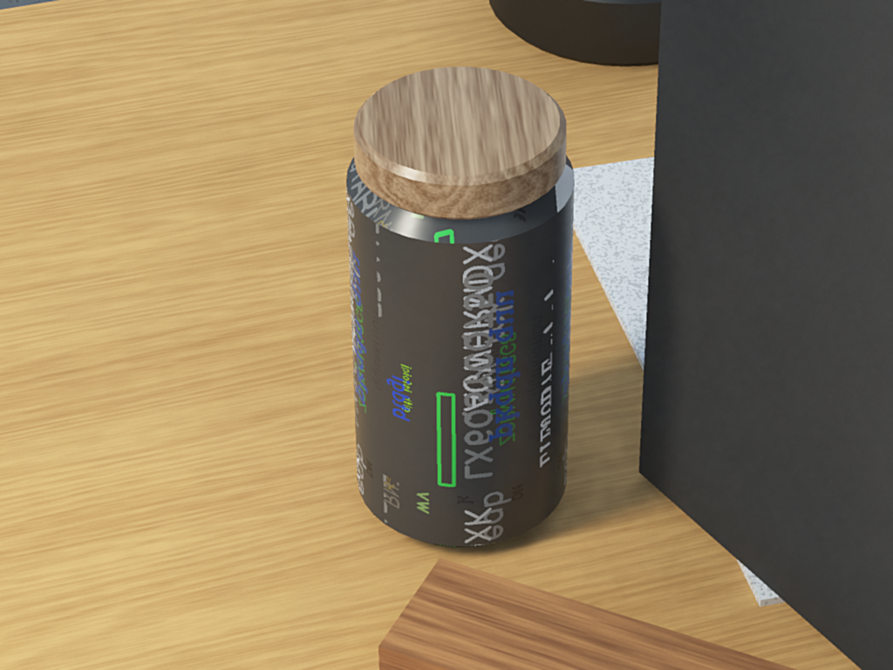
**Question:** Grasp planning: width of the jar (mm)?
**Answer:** Looks like 65 millimetres.

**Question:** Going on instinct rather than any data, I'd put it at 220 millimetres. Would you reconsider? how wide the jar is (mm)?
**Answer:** My estimate is 65 millimetres.

